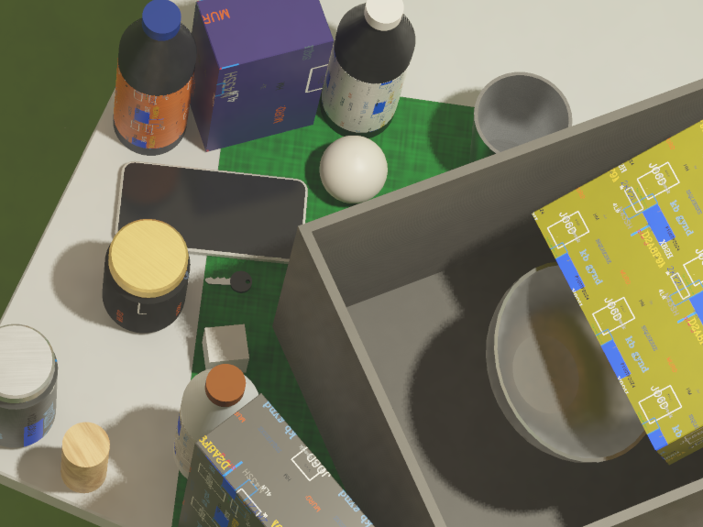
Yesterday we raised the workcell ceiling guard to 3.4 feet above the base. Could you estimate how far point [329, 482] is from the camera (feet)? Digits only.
6.5

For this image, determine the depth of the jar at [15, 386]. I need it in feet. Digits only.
6.9

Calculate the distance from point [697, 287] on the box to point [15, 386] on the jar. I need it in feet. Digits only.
1.7

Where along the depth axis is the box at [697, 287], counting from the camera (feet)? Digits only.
6.8

